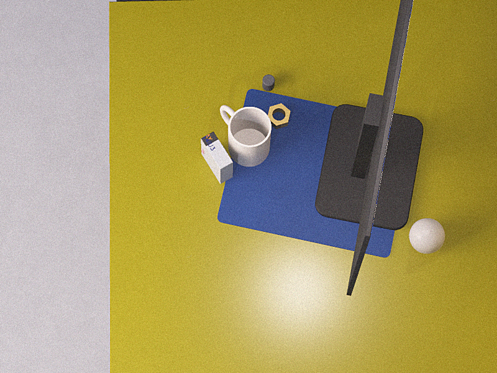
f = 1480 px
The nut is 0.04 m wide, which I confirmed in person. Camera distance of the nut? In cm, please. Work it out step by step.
True size ≈ 4.0 cm (from the question)
Opposite edges: (269, 119), (289, 112)
Apparent size = sqrt((289 - 269)^2 + (119 - 112)^2) = 21 px
Distance from the camera = focal length * true size / apparent size = 1480 * 4.0 / 21 = 281.9 cm
